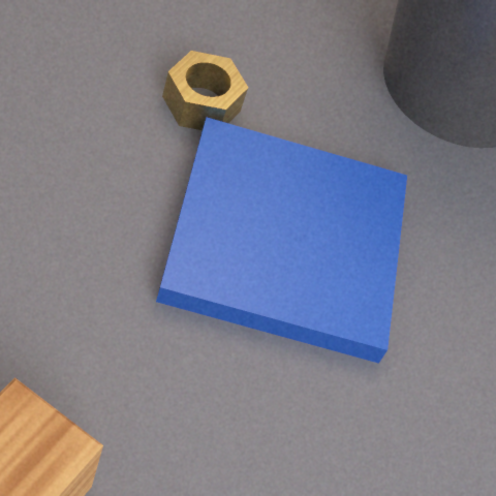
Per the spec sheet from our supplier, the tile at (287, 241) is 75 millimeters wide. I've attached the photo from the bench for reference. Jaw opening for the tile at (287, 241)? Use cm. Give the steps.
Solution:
Physical size ≈ 7.5 cm (given)
So the width is 7.5 cm.
